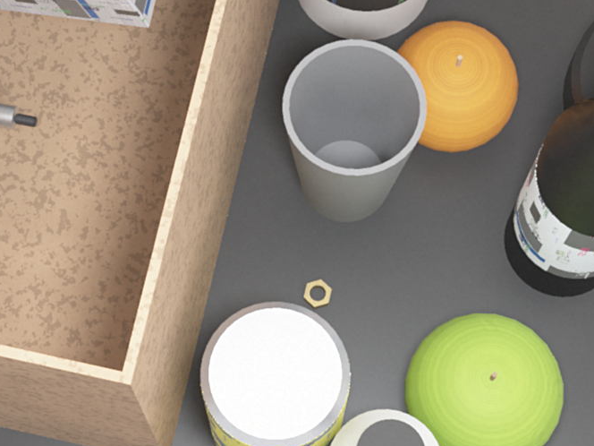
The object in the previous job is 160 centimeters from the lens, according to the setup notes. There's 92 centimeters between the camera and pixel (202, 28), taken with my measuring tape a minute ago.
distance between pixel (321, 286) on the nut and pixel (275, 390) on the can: 14 centimeters.
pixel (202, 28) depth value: 92 centimeters.
